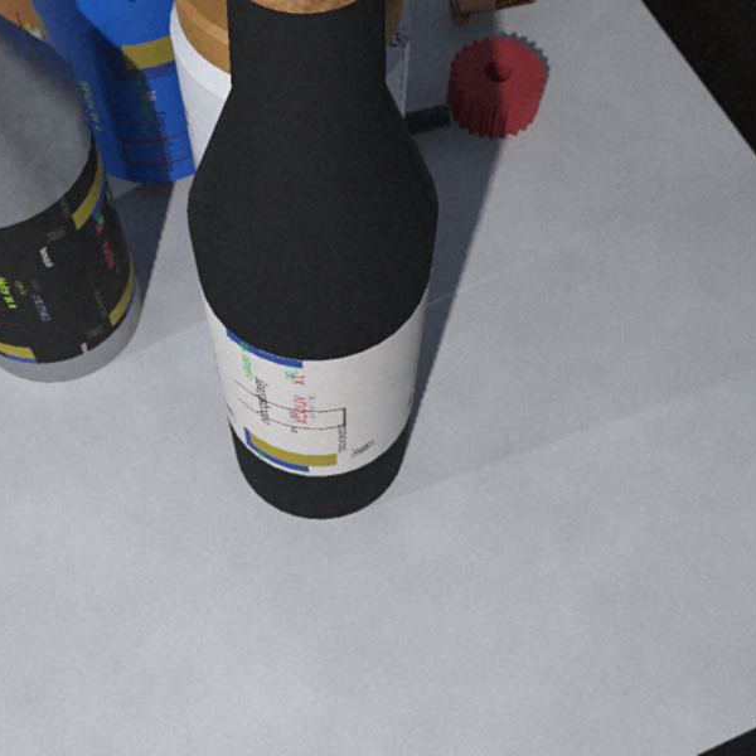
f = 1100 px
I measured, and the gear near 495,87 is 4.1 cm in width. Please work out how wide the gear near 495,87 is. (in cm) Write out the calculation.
Real size = 4.1 cm (given)
Answer: 4.1 cm
